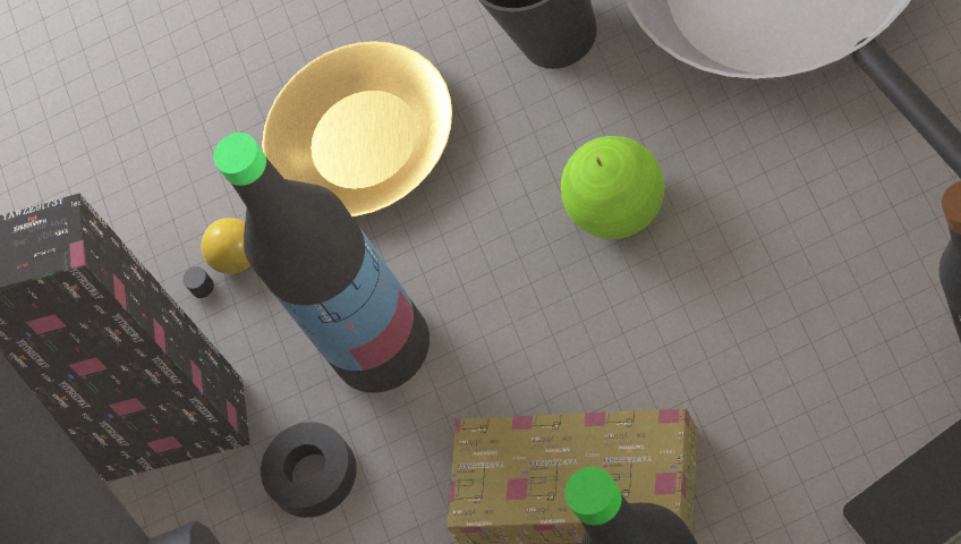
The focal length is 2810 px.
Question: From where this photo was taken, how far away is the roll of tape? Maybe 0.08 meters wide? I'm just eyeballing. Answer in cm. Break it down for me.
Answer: Physical size ≈ 6.6 cm
Edge pixels: (275, 502), (340, 437)
Size in pixels = sqrt((340 - 275)^2 + (502 - 437)^2) = 92 px
Distance from the camera = focal length * physical size / size in pixels = 2810 * 6.6 / 92 = 201.6 cm
